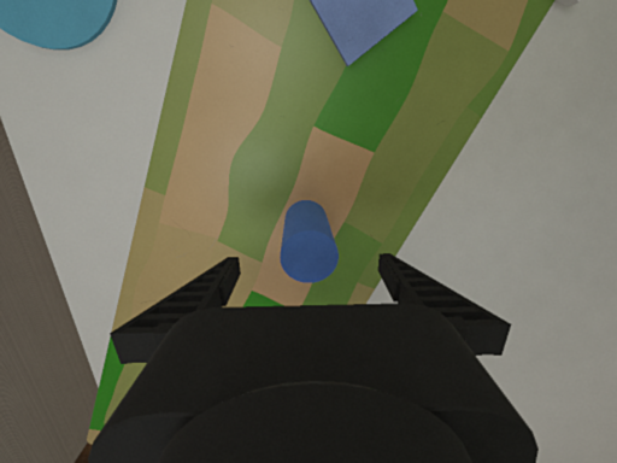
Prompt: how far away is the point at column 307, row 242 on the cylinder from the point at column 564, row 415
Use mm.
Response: 443 mm

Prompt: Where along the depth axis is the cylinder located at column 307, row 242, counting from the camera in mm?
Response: 162 mm

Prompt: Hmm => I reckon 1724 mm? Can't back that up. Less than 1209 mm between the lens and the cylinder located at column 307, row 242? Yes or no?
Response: Yes

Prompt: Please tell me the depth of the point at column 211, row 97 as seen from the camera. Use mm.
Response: 193 mm

